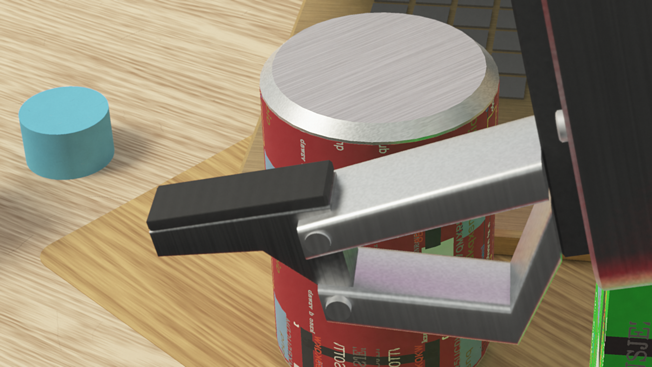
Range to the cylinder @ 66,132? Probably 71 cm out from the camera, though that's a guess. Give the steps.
Real span ≈ 3.6 cm
Edges: (22, 140), (111, 125)
Span in pixels = √((111 − 22)² + (140 − 125)²) = 90 px
Focal length ≈ 1600 px
Distance = focal length × real span / span in pixels = 1600 × 3.6 / 90 = 64.0 cm
